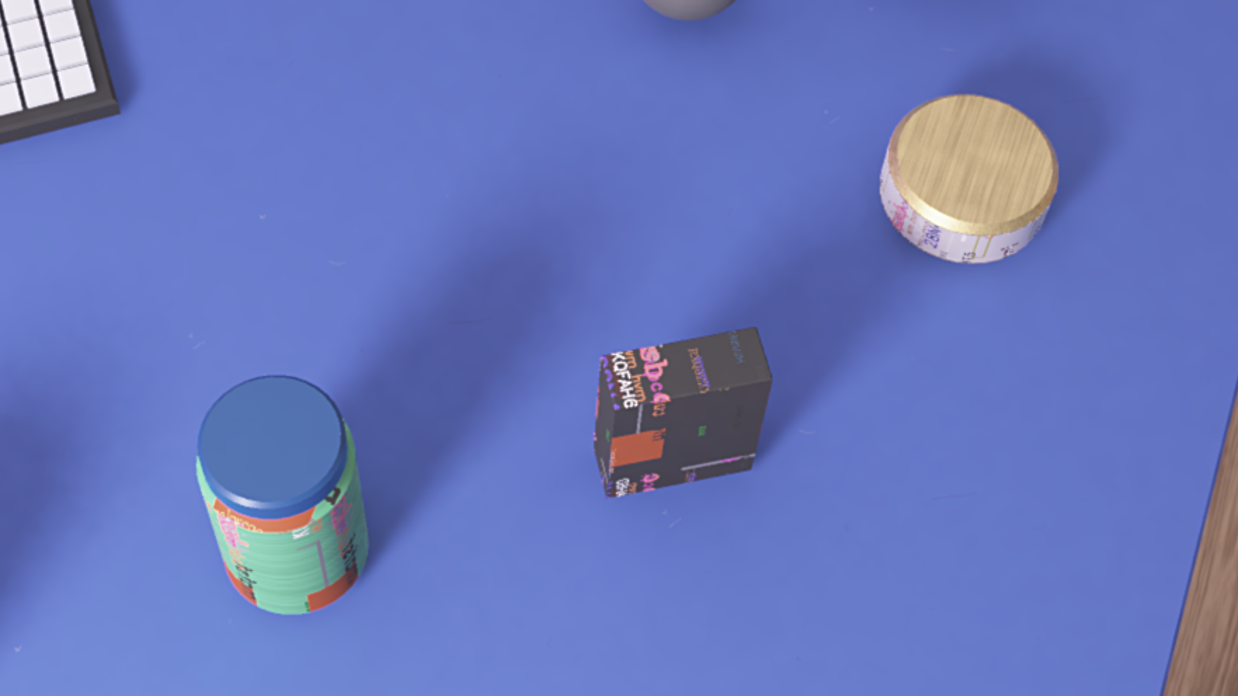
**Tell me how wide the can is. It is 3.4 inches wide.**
3.4 inches wide.

